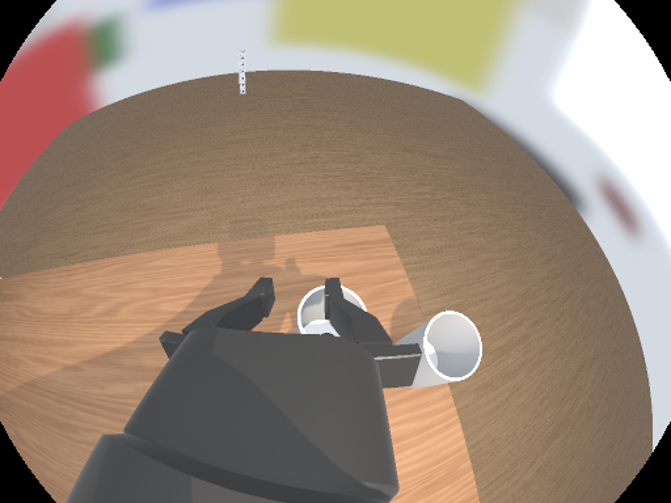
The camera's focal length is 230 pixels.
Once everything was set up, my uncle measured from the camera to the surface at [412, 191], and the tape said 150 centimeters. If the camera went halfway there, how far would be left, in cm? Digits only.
75
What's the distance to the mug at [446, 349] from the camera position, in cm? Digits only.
27.1
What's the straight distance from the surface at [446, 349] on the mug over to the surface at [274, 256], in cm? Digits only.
28.3
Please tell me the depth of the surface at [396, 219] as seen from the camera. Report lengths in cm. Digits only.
131.5
